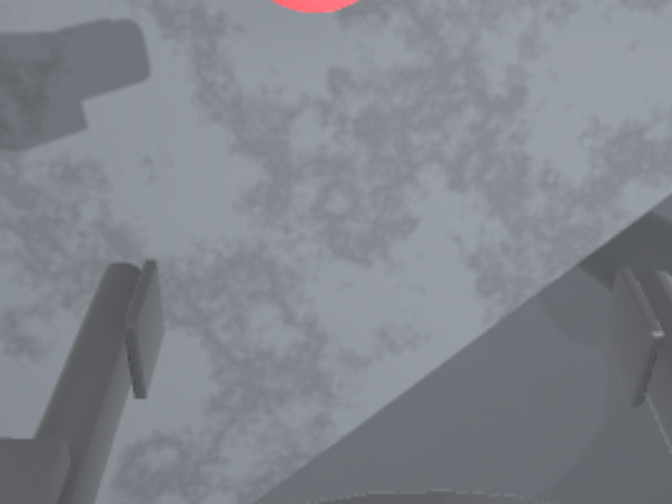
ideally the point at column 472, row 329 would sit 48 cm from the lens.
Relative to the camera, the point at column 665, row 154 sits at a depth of 41 cm.
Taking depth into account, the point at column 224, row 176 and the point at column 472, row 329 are 15 cm apart.
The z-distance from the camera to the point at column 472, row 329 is 42 cm.
